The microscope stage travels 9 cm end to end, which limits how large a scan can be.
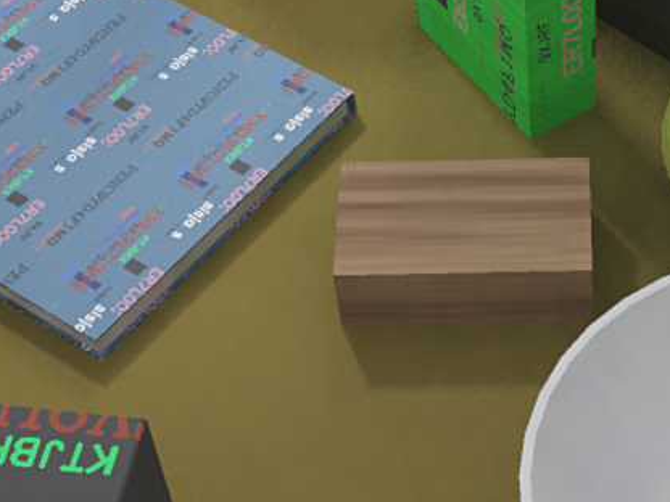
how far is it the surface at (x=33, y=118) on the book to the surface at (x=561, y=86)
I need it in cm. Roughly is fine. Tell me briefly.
approx 18 cm
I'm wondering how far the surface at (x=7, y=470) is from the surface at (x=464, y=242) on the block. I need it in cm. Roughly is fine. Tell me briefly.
About 16 cm.
